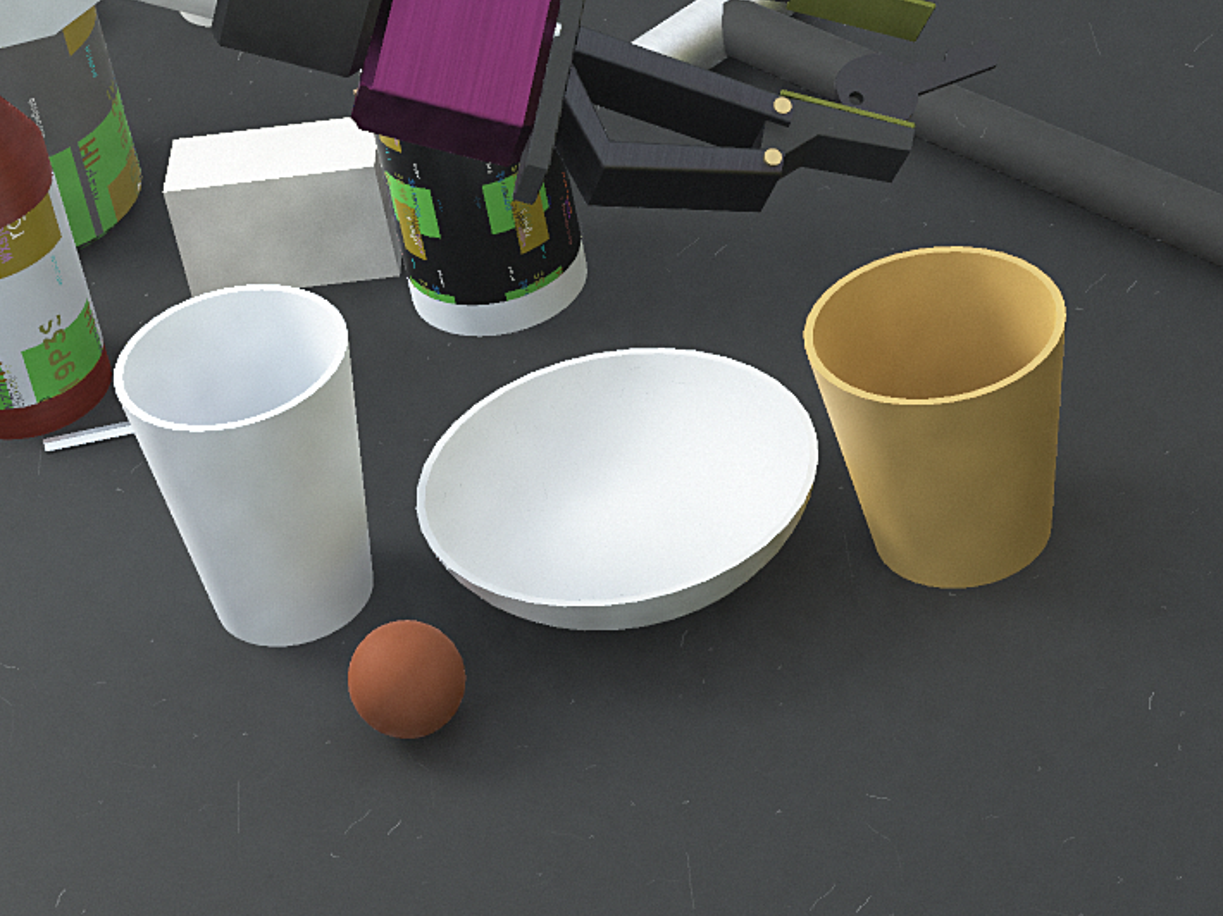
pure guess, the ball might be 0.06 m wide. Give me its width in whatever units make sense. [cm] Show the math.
Distance from the camera ≈ 130.1 cm
Opposite edges: (348, 679), (464, 679)
Apparent size = 464 − 348 = 116 px
Focal length ≈ 3880 px
True size = distance from the camera × apparent size / focal length = 130.1 × 116 / 3880 = 3.9 cm
